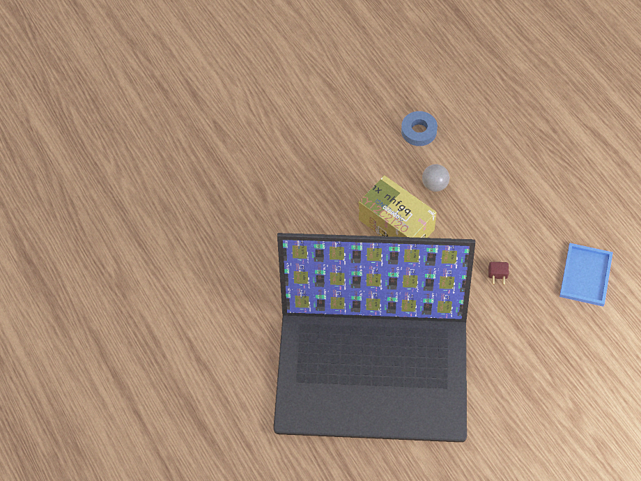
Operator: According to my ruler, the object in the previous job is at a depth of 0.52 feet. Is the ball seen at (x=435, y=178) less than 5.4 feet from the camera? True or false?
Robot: false
